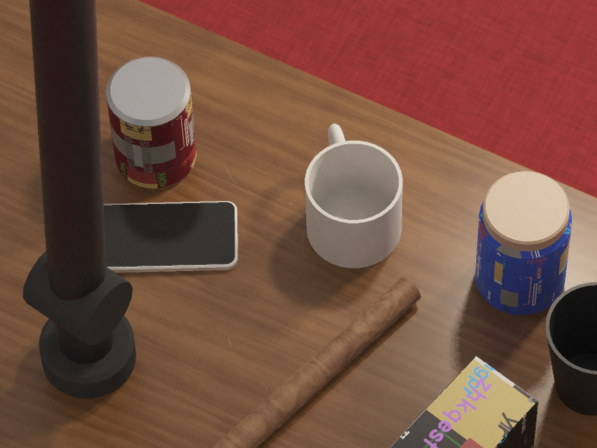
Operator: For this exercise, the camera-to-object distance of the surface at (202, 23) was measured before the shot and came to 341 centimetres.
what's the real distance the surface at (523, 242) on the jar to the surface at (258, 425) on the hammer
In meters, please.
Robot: roughly 0.27 m
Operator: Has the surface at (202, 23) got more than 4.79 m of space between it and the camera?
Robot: no
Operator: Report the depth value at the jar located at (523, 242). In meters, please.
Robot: roughly 2.37 m
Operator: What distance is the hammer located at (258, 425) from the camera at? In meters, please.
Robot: roughly 2.39 m
